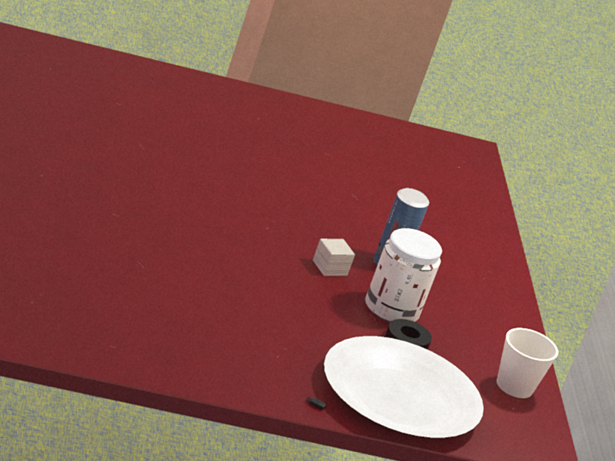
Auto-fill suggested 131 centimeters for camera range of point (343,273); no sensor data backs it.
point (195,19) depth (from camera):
637 centimeters
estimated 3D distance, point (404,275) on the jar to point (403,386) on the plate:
19 centimeters
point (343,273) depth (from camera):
379 centimeters
